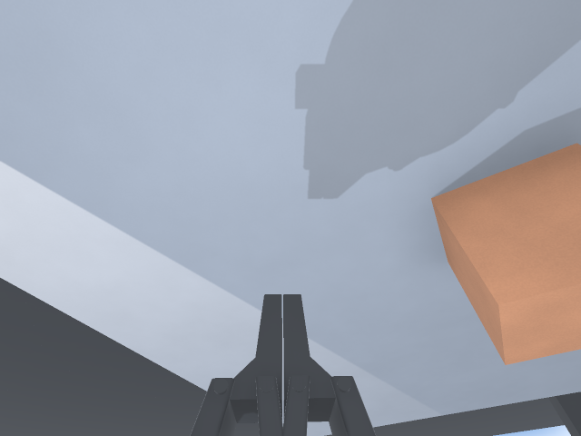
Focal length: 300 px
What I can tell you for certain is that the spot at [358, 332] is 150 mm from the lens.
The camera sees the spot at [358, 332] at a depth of 150 mm.
